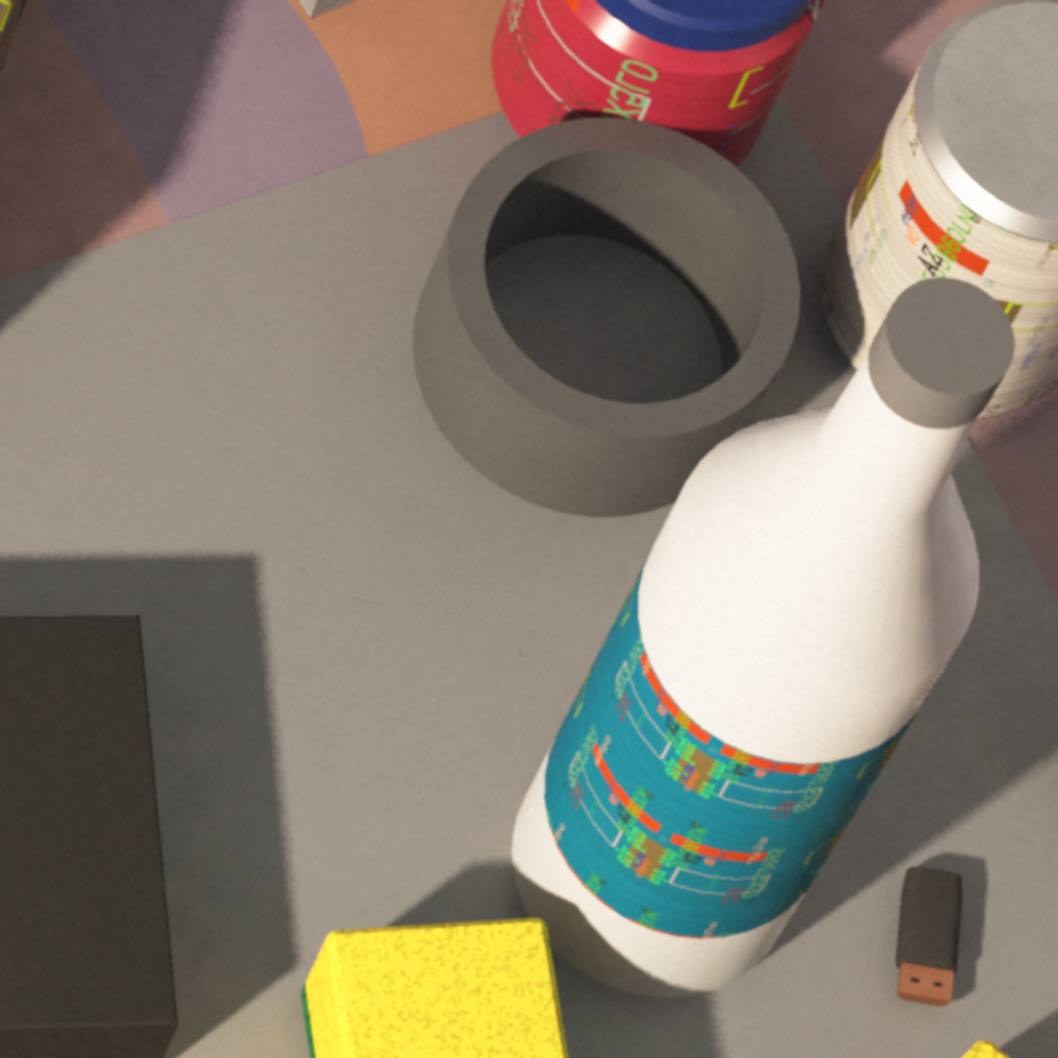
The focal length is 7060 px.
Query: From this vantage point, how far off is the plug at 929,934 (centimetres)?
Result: 185 cm.
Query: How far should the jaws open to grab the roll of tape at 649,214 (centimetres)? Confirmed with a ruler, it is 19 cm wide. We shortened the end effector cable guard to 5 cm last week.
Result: 19 cm.
